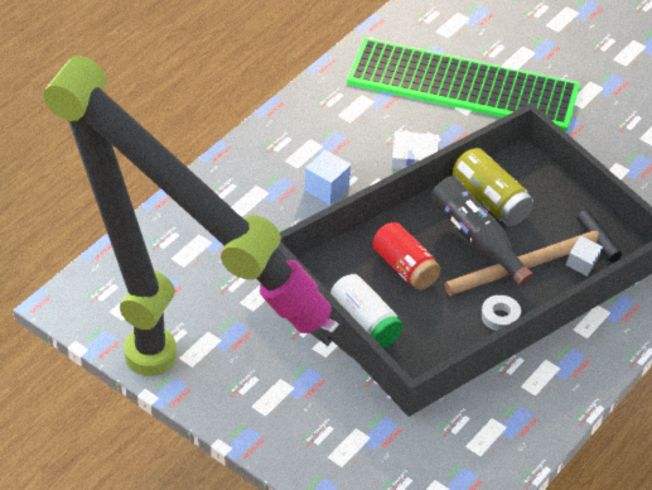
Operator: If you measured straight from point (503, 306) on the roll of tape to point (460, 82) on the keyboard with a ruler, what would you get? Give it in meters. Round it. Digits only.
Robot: 0.6
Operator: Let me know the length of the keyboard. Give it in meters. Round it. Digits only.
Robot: 0.4
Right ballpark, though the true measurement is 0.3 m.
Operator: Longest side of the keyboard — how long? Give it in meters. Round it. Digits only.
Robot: 0.3
